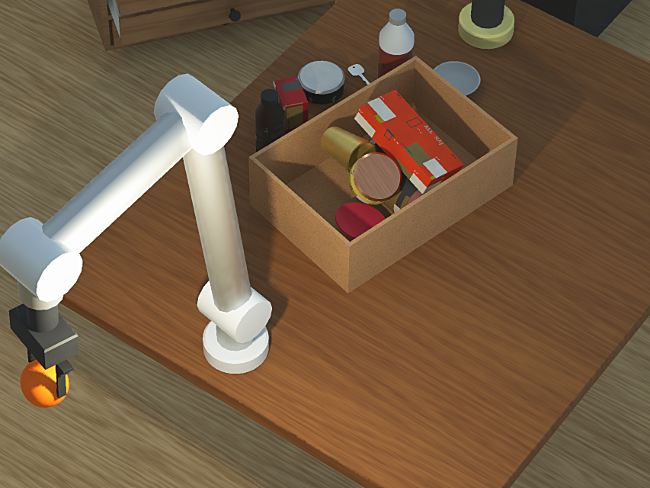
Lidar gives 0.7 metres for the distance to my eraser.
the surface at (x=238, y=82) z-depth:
5 metres
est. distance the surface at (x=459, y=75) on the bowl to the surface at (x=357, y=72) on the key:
0.19 metres
